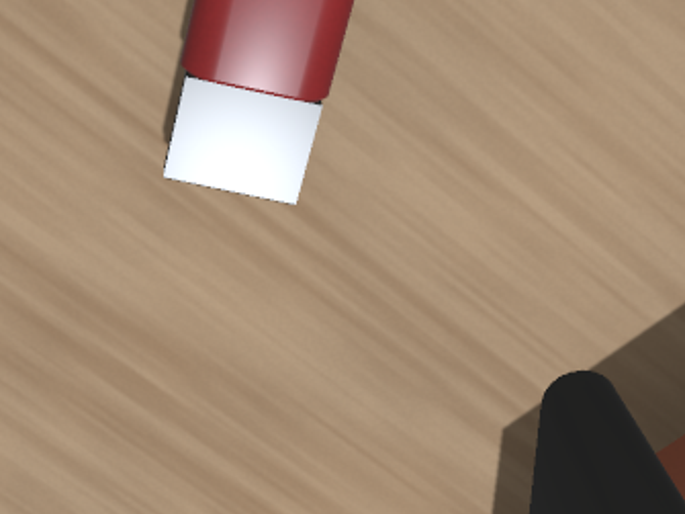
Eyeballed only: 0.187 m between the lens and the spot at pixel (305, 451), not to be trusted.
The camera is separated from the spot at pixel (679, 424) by 0.263 m.
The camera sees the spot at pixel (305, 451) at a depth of 0.259 m.
